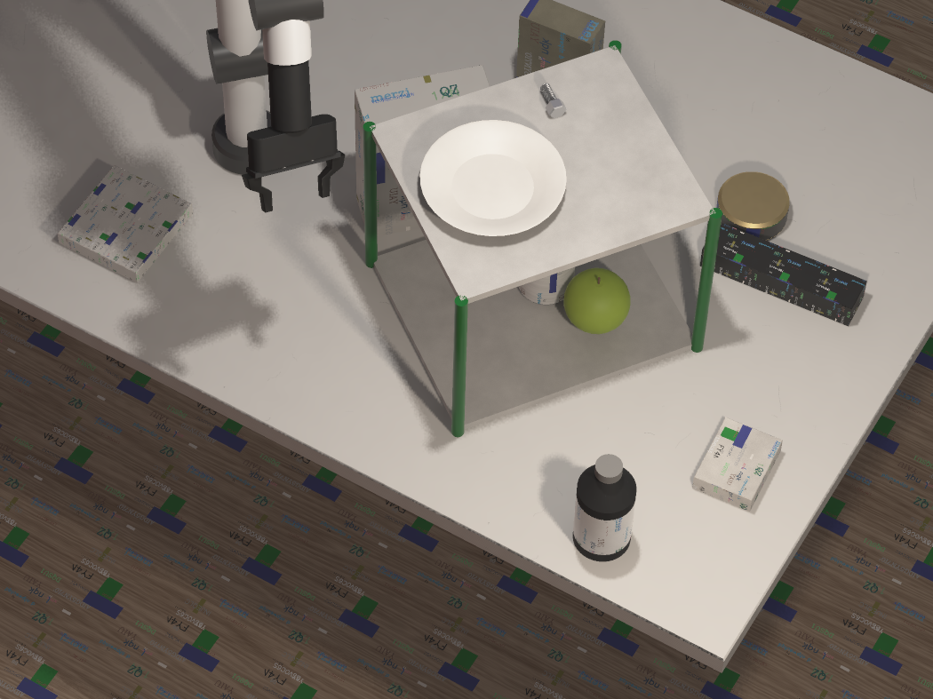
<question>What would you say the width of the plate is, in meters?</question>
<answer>I'd put it at 0.16 meters.</answer>
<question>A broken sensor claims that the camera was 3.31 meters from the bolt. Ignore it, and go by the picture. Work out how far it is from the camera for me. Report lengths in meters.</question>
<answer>Its depth is about 3.4 meters.</answer>
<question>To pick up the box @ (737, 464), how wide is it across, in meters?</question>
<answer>It's about 0.07 meters across.</answer>
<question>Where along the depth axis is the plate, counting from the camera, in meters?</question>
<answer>About 3.36 meters from the camera.</answer>
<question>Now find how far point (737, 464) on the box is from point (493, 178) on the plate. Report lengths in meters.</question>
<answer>Looks like 0.43 meters.</answer>
